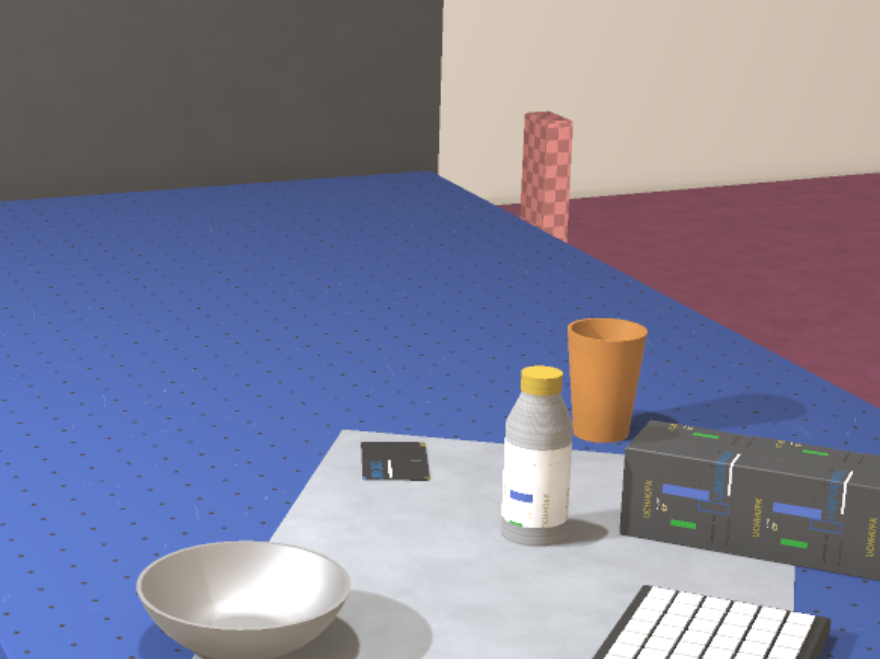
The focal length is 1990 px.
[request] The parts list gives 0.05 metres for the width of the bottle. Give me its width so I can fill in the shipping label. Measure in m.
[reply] 0.05 metres
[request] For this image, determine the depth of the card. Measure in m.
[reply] 1.68 metres from the camera.
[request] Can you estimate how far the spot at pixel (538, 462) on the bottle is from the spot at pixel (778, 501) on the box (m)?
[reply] It comes to 0.18 metres.
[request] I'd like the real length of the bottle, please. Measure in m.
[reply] 0.14 metres.
